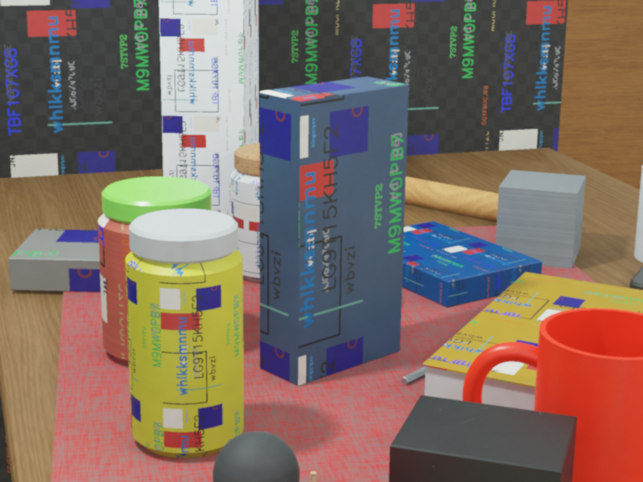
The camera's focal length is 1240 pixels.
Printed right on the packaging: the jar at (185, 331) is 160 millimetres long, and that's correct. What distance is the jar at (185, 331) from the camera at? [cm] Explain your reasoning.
Real span = 16.0 cm (your figure)
Endpoints: (183, 209), (185, 458)
Span in the image = √((185 - 183)² + (458 - 209)²) = 249 px
Depth = focal length × real span / span in the image = 1240 × 16.0 / 249 = 79.7 cm
